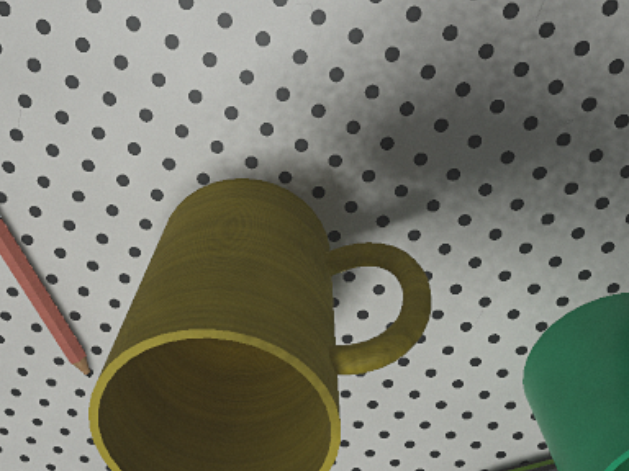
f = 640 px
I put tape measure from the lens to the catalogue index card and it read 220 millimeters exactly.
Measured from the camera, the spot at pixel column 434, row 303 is 310 millimeters away.
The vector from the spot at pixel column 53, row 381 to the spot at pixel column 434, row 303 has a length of 204 millimeters.
